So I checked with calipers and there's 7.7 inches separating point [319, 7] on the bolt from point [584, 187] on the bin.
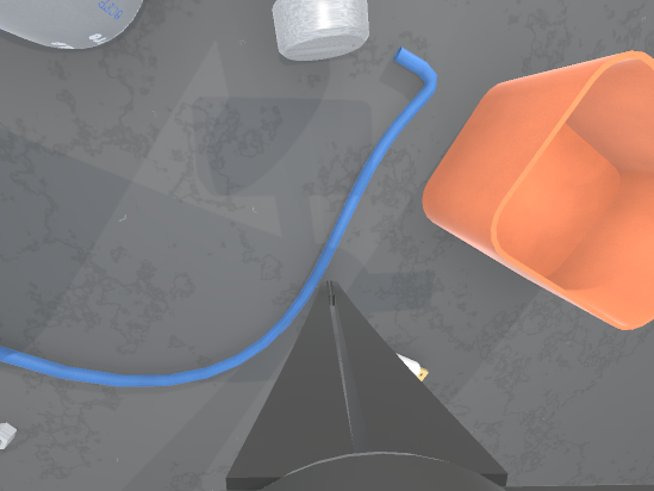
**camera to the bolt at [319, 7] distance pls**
That's 3.9 inches.

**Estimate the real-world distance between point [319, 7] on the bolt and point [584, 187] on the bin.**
That's given as 7.7 inches.

